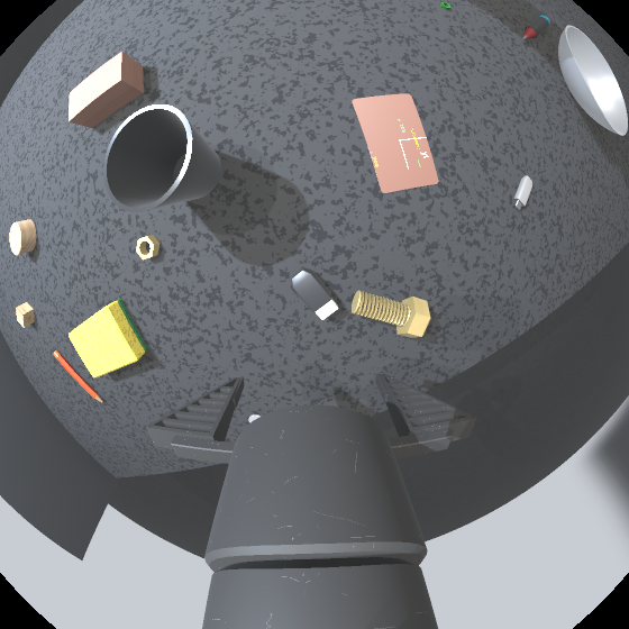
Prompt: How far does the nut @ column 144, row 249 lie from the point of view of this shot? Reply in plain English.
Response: Seen from the camera, the nut @ column 144, row 249 lies at a depth of 18.9 cm.

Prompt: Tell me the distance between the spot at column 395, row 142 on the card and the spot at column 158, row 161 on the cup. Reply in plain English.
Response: Going straight from the spot at column 395, row 142 on the card to the spot at column 158, row 161 on the cup covers 18.7 cm.

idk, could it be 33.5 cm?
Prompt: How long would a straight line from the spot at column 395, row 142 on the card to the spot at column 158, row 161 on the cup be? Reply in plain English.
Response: Going straight from the spot at column 395, row 142 on the card to the spot at column 158, row 161 on the cup covers 18.7 cm.

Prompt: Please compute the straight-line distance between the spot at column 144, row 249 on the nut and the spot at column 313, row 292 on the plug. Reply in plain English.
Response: Between the spot at column 144, row 249 on the nut and the spot at column 313, row 292 on the plug, the distance is 16 cm.

